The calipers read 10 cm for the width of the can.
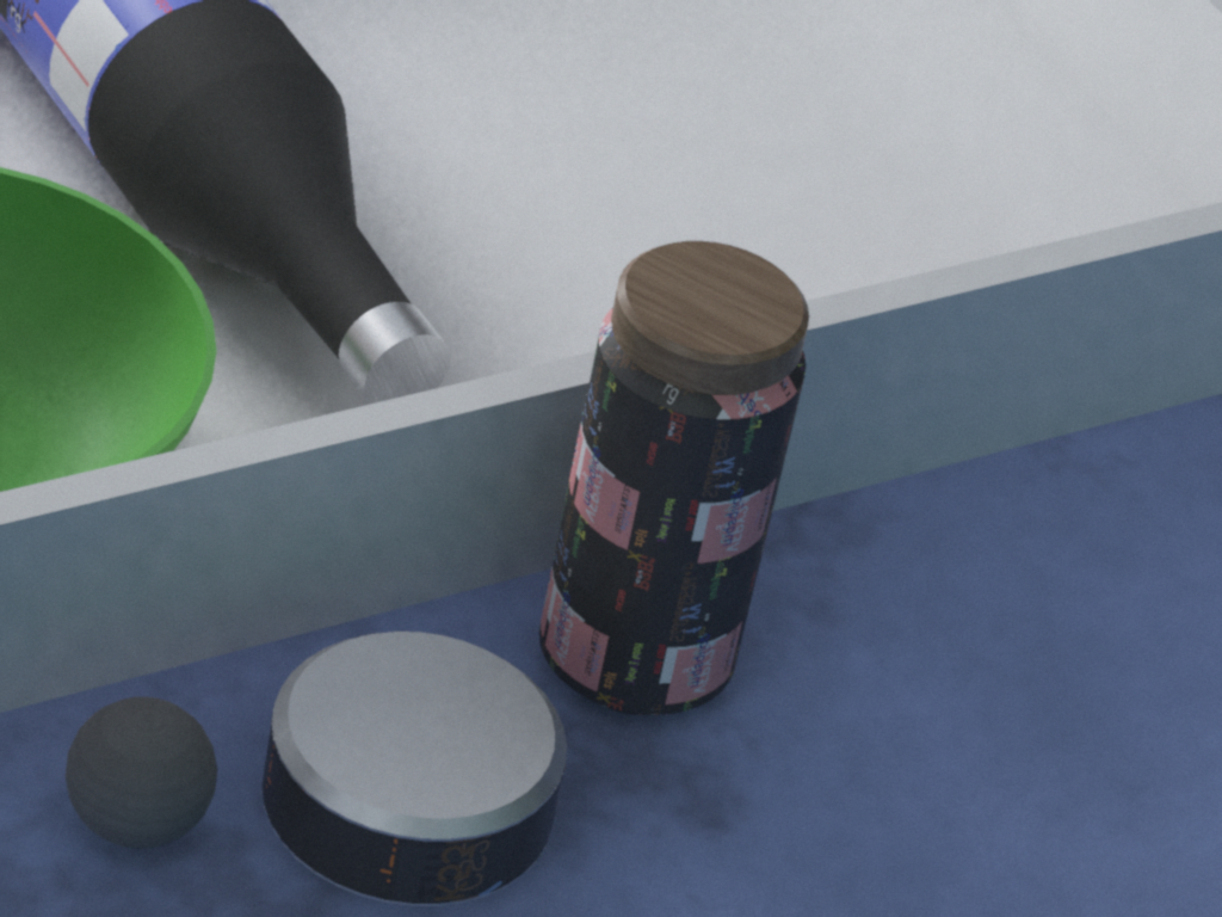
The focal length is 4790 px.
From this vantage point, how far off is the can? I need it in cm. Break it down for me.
True span ≈ 10.0 cm (given)
Endpoints: (267, 746), (558, 791)
Span in pixels = sqrt((558 - 267)^2 + (791 - 746)^2) = 294 px
Distance = focal length * true span / span in pixels = 4790 * 10.0 / 294 = 162.9 cm
